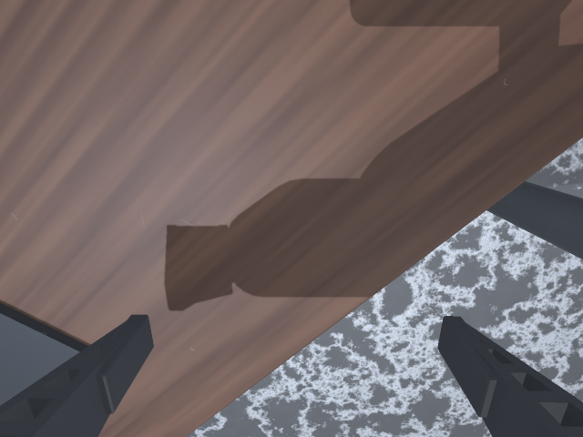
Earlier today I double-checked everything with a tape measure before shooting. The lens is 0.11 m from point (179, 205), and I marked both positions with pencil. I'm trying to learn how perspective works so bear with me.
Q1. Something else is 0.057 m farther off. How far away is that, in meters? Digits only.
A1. 0.167

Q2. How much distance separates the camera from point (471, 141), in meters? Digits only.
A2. 0.102

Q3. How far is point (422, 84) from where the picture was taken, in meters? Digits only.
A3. 0.097

